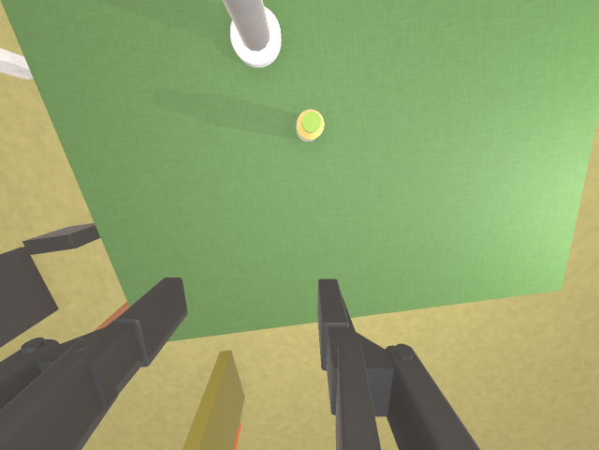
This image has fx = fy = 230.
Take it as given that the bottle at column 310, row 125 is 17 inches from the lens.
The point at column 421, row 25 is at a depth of 20 inches.
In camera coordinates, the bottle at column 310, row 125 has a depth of 17 inches.
